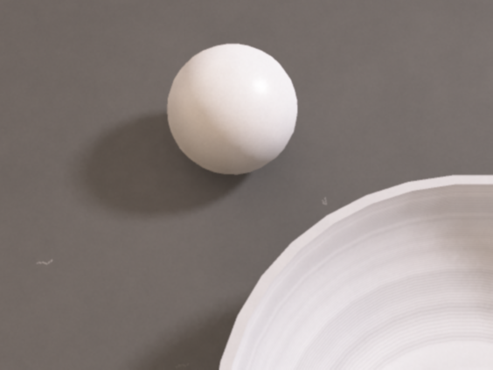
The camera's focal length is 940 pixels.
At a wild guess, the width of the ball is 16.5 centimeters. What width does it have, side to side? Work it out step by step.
Distance from the camera ≈ 29.7 cm
Edge pixels: (168, 108), (296, 108)
Apparent size = 296 − 168 = 128 px
True size = distance from the camera × apparent size ÷ focal length = 29.7 × 128 ÷ 940 = 4.0 cm
